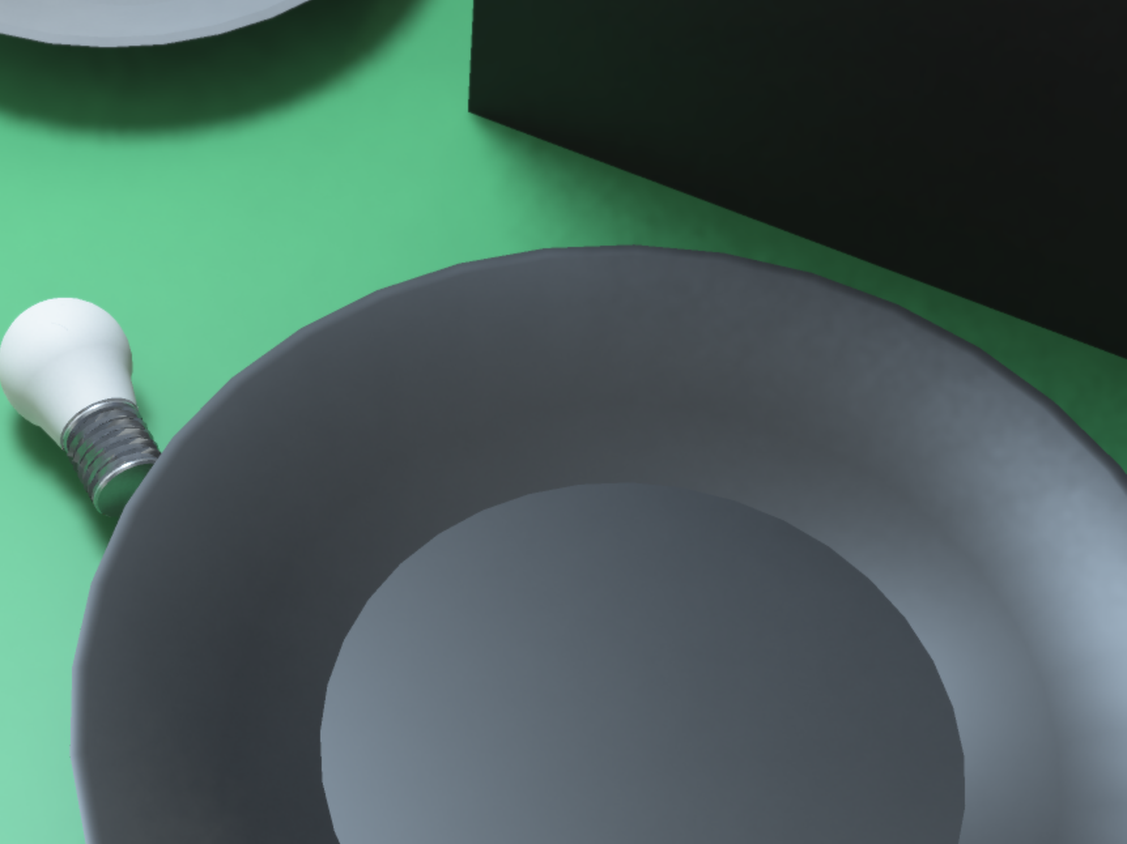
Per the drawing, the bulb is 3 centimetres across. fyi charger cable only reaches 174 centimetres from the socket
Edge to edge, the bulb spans 3 centimetres.
